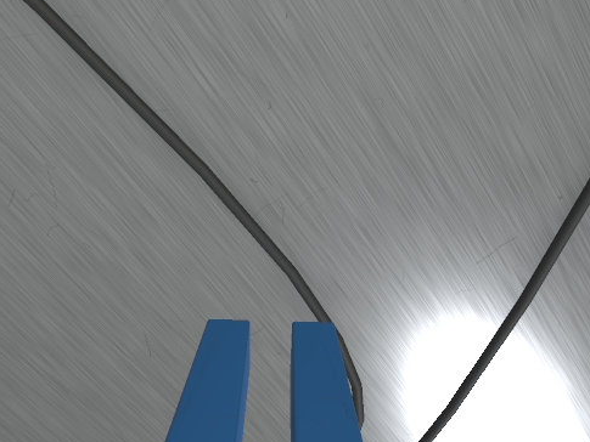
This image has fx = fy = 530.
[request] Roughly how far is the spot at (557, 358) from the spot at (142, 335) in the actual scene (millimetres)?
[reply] ~134mm
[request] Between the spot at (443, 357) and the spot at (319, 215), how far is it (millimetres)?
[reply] ~65mm
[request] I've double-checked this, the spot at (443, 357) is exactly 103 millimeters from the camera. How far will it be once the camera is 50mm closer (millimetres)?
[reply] 53mm
